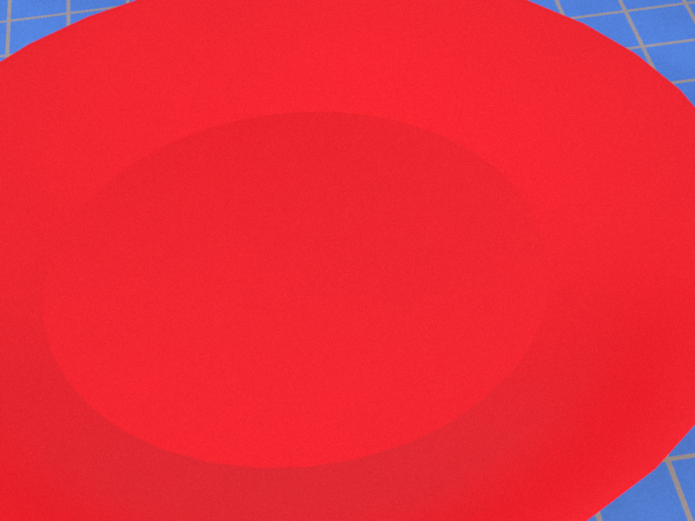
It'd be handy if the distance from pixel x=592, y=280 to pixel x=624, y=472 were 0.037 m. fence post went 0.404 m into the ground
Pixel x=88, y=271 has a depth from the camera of 0.387 m.
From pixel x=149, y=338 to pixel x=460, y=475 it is 0.09 m.
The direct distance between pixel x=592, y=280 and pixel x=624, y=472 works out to 0.071 m.
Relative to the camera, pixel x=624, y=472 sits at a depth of 0.309 m.
